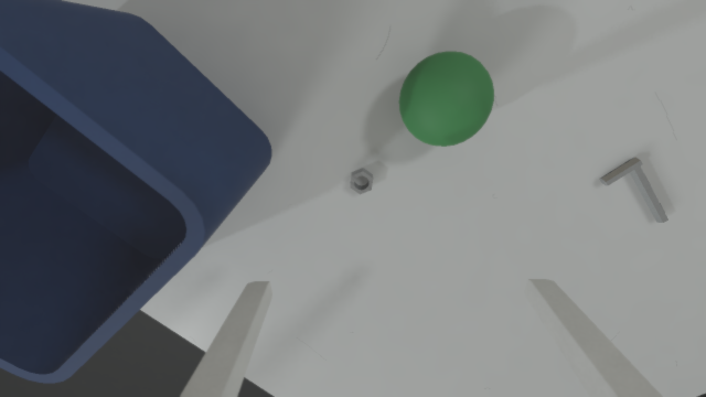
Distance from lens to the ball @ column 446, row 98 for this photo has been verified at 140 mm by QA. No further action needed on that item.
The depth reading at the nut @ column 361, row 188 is 205 mm.
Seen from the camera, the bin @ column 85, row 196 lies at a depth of 213 mm.
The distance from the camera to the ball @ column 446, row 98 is 140 mm.
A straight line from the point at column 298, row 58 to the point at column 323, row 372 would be 268 mm long.
